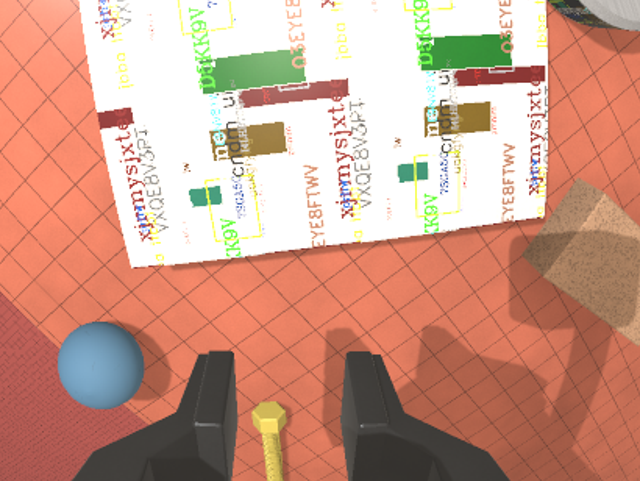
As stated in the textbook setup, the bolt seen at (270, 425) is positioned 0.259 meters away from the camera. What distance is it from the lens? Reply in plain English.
The depth is 0.259 meters.
